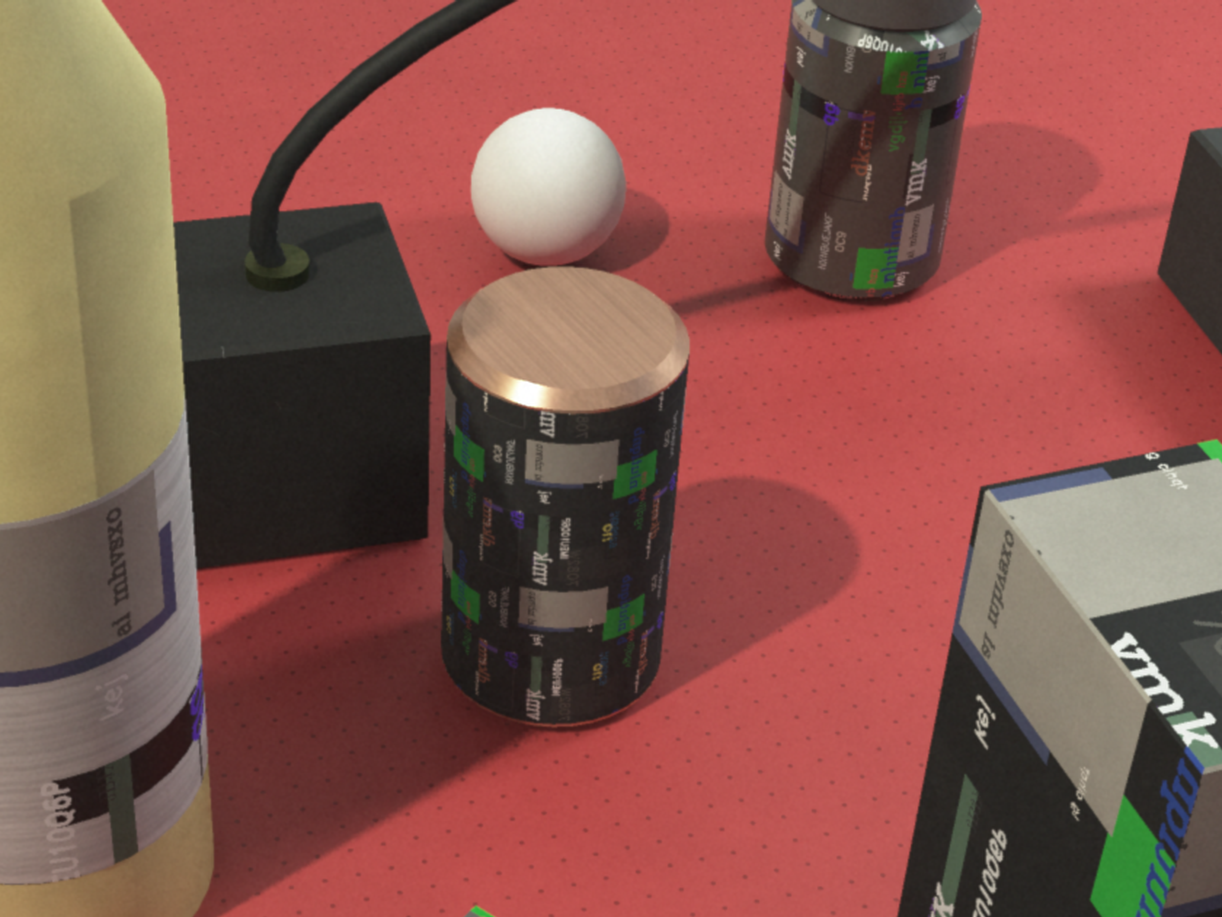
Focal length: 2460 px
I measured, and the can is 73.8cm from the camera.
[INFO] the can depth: 73.8cm
